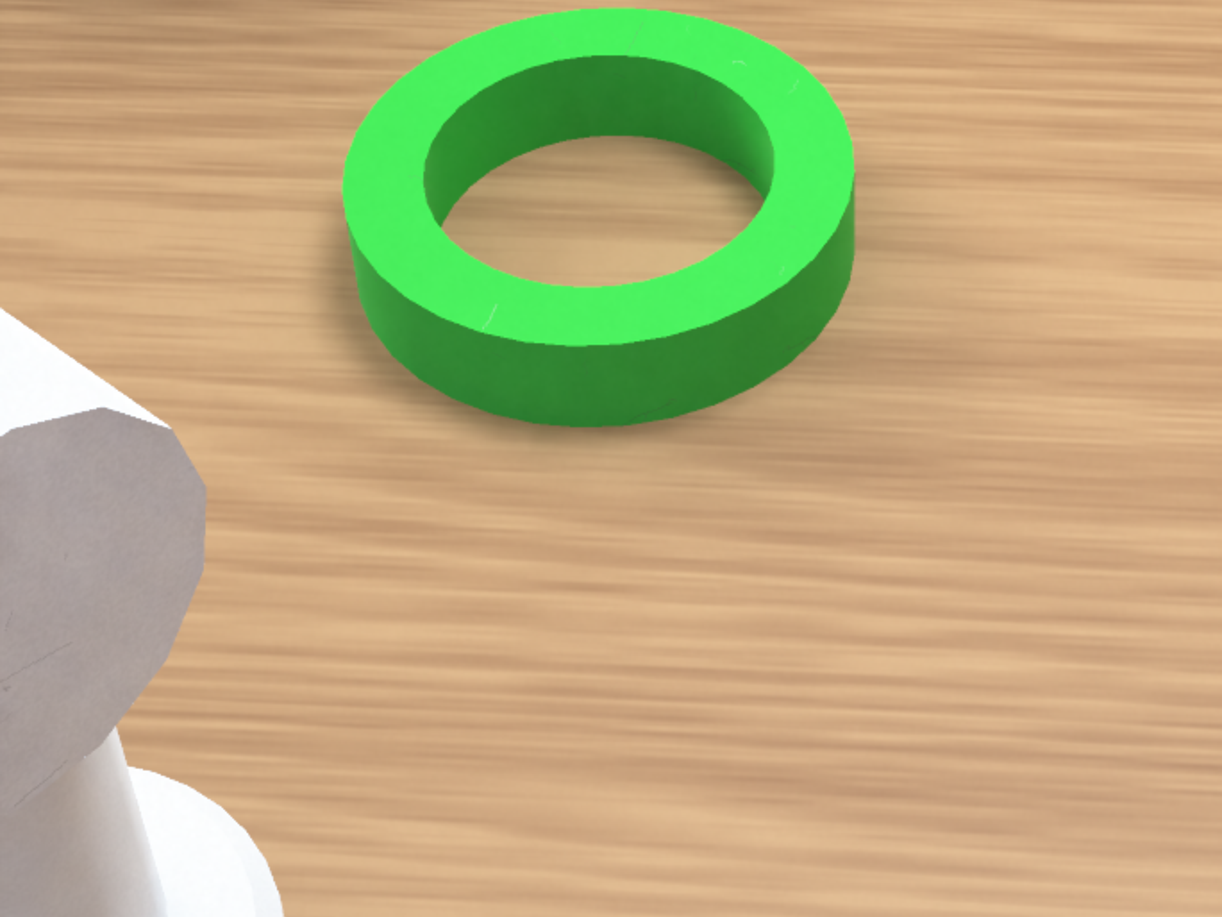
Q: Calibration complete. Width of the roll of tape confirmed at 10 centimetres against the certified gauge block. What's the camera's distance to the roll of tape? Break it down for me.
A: Actual size ≈ 10.0 cm (your figure)
Edge pixels: (349, 230), (852, 205)
Size in pixels = √((852 - 349)² + (230 - 205)²) = 504 px
Focal length ≈ 2890 px
Distance from the camera = focal length · actual size / size in pixels = 2890 · 10.0 / 504 = 57.3 cm
